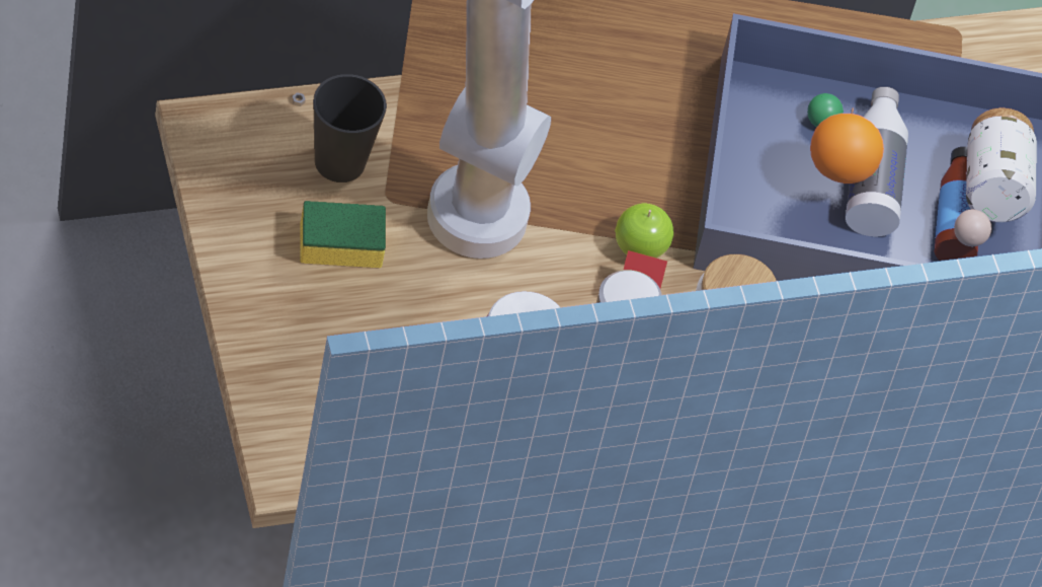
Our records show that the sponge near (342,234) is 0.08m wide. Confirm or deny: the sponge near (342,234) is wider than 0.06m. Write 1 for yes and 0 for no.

1

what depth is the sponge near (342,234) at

4.12m from the camera.

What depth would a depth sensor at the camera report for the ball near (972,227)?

That's 4.19m.

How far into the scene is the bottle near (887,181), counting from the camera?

4.23m.

